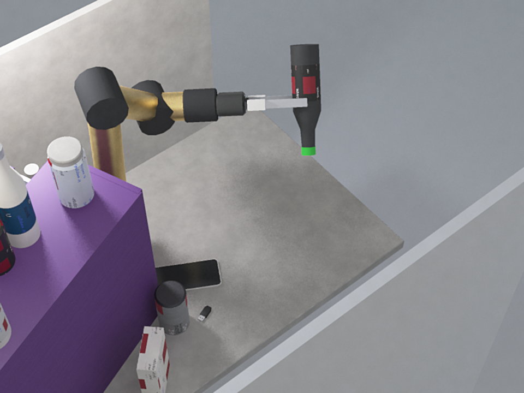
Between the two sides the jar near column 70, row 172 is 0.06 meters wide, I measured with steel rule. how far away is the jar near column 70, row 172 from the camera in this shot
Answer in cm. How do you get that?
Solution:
Actual size = 6.0 cm, as given
Edges: (52, 176), (88, 167)
Apparent size = sqrt((88 - 52)^2 + (176 - 167)^2) = 37 px
Focal length: about 900 px
Distance from the camera = focal length * actual size / apparent size = 900 * 6.0 / 37 = 145.9 cm
